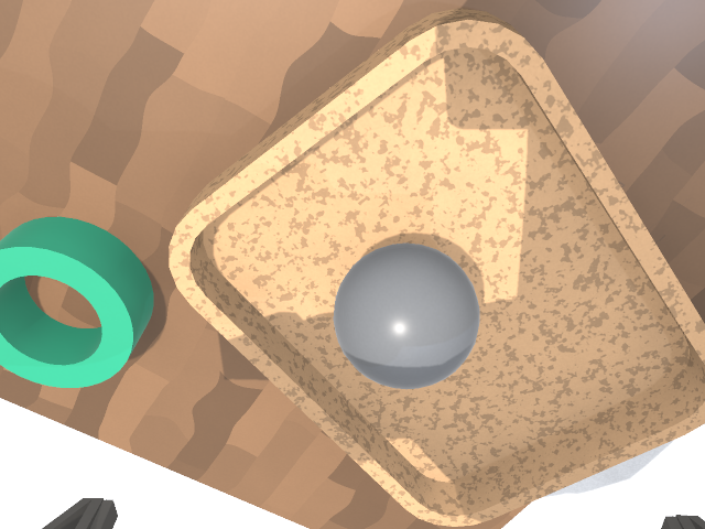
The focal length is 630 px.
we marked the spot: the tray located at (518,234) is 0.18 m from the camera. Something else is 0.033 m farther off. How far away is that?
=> 0.213 m.
